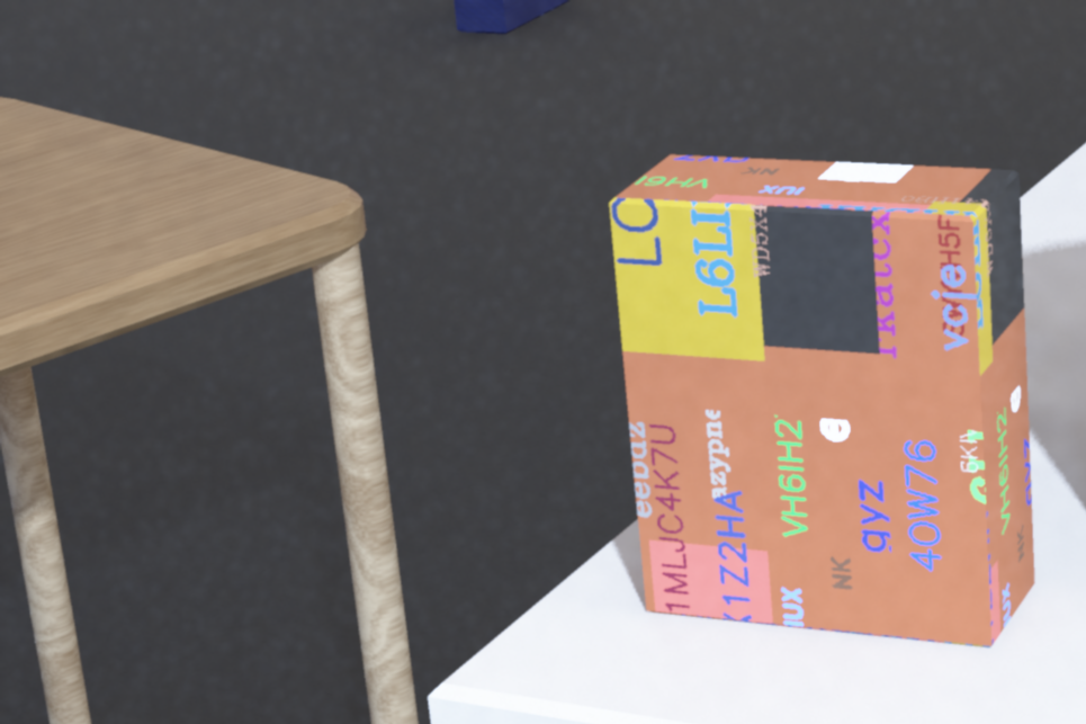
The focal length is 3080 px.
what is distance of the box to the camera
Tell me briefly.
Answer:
Its depth is about 539 millimeters.
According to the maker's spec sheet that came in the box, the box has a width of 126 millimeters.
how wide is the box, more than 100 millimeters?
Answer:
yes
